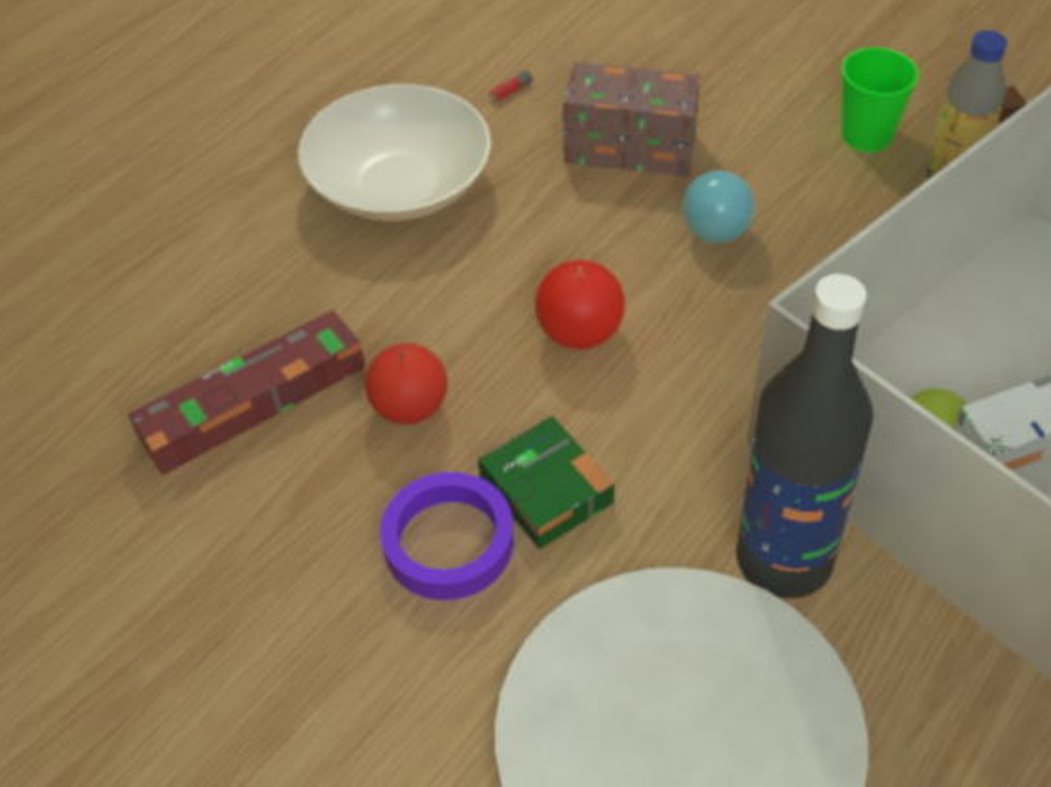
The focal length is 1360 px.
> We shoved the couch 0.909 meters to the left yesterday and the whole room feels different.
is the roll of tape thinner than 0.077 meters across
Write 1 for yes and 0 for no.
0
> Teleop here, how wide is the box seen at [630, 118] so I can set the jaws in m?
approximately 0.124 meters
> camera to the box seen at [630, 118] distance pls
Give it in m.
approximately 1.286 meters
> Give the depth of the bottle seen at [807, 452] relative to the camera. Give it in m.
approximately 0.885 meters
